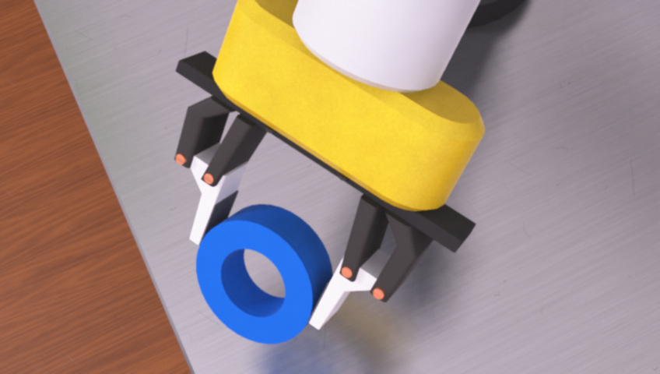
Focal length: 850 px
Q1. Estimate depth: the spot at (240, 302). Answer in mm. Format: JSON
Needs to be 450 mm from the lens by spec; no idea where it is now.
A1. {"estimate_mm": 375}

